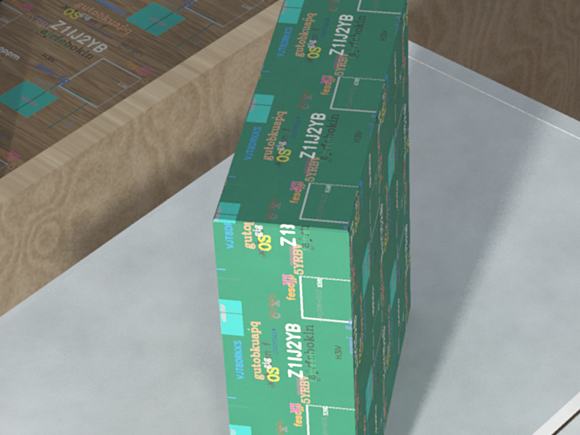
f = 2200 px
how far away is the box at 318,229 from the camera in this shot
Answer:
88.8 centimeters
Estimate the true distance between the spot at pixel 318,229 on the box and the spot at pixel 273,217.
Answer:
2 centimeters
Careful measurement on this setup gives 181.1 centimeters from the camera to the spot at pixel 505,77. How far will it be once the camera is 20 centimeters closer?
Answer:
161.1 centimeters
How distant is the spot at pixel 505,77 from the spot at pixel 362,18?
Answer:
82.4 centimeters
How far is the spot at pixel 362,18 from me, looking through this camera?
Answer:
100 centimeters
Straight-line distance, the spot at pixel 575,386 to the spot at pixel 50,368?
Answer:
26.4 centimeters
